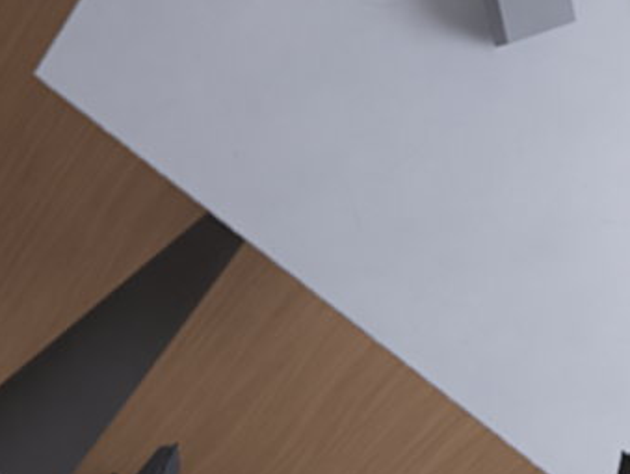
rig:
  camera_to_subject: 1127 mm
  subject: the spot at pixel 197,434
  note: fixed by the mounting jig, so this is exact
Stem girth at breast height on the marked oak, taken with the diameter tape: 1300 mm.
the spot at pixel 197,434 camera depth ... 1127 mm
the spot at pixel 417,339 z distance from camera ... 318 mm
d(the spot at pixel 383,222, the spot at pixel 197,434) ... 945 mm
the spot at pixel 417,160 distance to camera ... 294 mm
